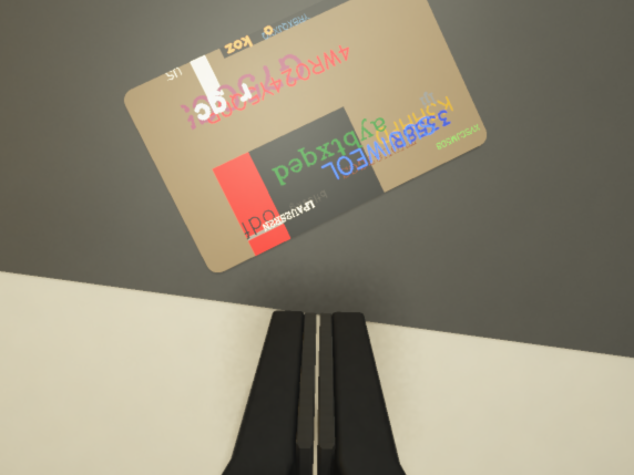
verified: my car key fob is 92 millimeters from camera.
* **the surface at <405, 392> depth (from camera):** 117 millimeters
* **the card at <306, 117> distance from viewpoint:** 109 millimeters
